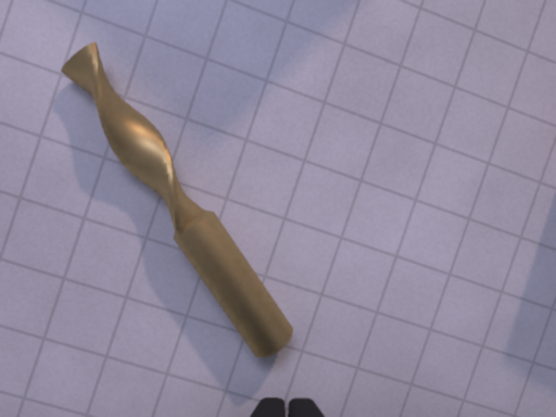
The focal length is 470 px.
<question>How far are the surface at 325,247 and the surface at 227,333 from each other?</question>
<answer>~3.3cm.</answer>
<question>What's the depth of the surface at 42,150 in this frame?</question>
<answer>~10.9cm.</answer>
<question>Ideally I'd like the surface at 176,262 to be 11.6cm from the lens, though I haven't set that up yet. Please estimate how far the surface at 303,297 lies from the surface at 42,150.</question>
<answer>~7.2cm.</answer>
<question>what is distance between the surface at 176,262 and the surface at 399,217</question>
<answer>~5.7cm.</answer>
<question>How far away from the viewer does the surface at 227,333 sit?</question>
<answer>~11.6cm.</answer>
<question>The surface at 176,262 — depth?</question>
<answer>~11.3cm.</answer>
